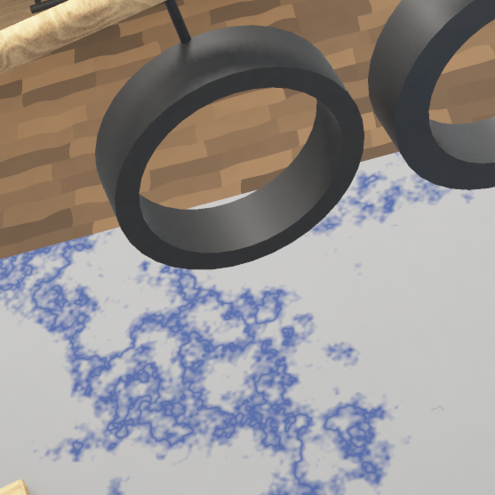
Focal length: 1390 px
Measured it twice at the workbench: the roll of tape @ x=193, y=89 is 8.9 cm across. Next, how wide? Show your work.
Actual size ≈ 8.9 cm (your figure)
There's nothing to calculate: the width is 8.9 cm.
